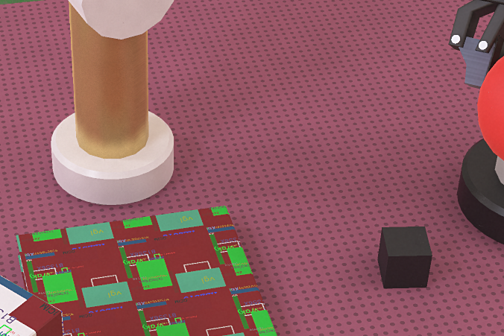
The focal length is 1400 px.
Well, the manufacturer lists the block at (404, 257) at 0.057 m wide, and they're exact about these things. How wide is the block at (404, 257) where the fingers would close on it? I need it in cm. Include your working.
True size = 5.7 cm (your figure)
So the width is 5.7 cm.
